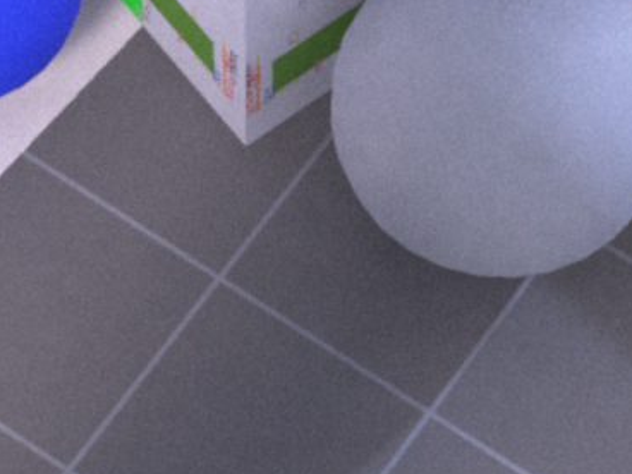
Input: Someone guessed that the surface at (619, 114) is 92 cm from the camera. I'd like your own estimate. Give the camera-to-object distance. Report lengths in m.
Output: 0.732
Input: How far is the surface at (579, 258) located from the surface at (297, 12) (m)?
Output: 0.075
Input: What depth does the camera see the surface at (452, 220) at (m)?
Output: 0.737
